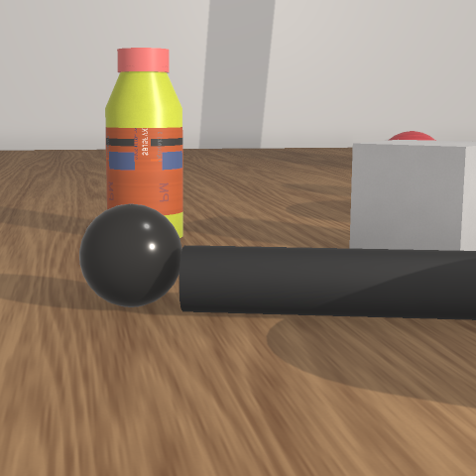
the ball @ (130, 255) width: 4 cm
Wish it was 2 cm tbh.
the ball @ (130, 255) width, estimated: 4 cm
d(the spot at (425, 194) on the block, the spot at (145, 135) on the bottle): 16 cm
